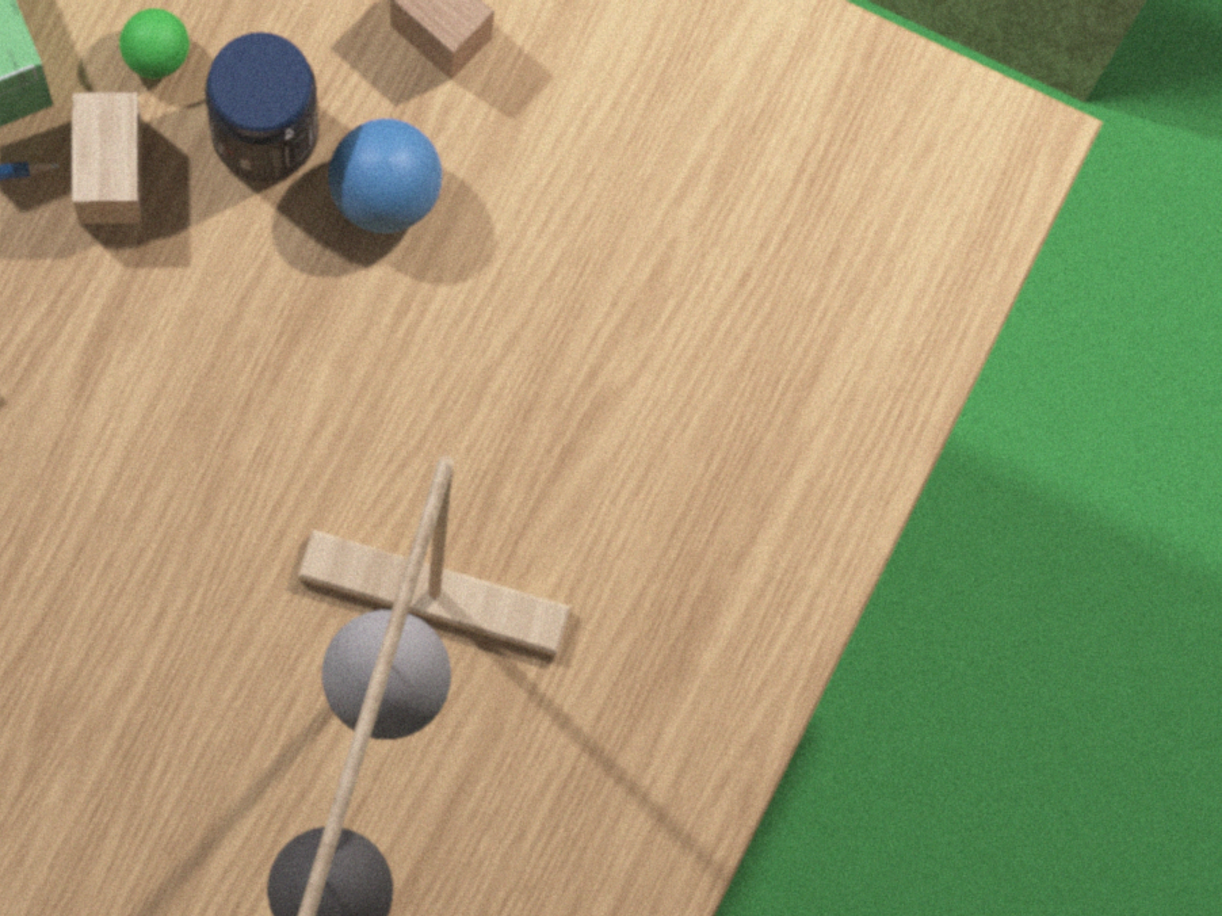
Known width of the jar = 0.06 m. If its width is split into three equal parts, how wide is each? 0.02 m
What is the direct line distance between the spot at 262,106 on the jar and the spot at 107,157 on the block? 0.1 m
